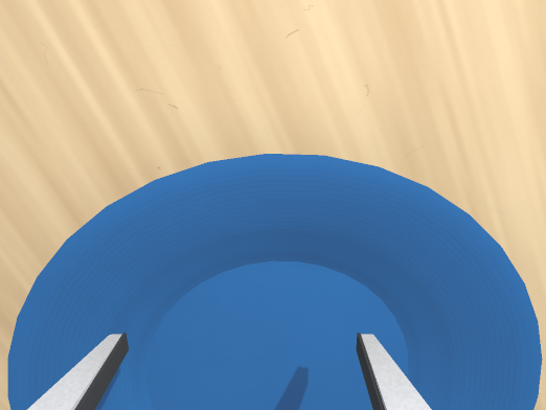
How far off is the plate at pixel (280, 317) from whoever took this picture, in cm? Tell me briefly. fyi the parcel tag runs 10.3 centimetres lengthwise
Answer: Estimated at 11.3 centimetres.
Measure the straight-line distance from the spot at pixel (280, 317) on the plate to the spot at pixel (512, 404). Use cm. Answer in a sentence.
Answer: That's roughly 7.4 centimetres.
